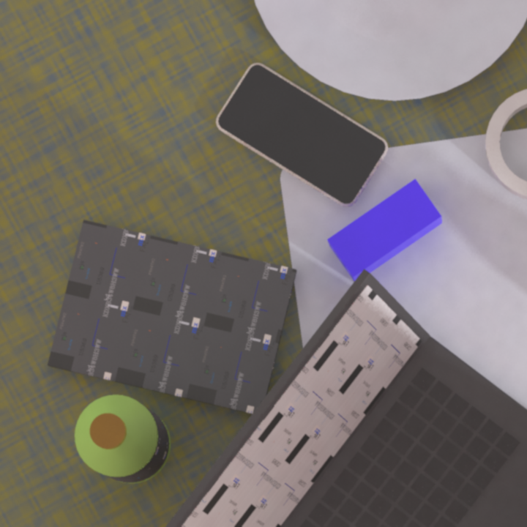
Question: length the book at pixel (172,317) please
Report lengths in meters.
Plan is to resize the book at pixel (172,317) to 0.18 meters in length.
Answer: 0.2 meters

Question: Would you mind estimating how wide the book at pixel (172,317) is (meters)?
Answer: 0.13 meters

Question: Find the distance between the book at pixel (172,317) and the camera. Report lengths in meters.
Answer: 3.11 meters

